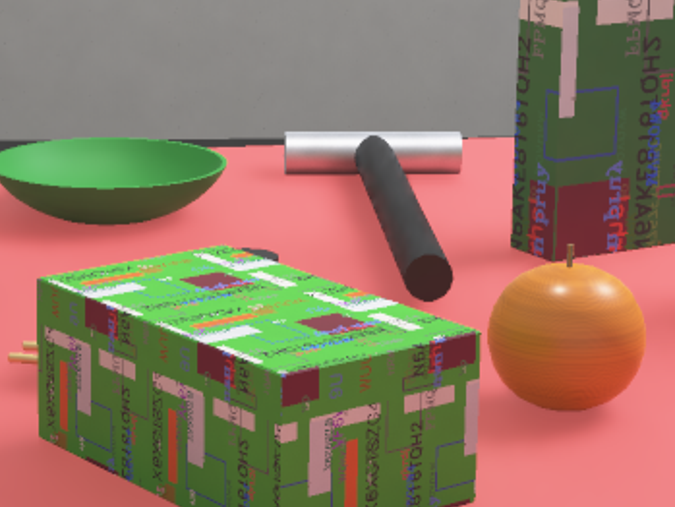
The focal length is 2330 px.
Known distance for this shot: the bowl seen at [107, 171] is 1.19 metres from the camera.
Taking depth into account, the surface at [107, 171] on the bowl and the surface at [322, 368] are 0.498 metres apart.
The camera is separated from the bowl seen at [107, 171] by 1.19 metres.
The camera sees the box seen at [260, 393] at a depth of 0.711 metres.
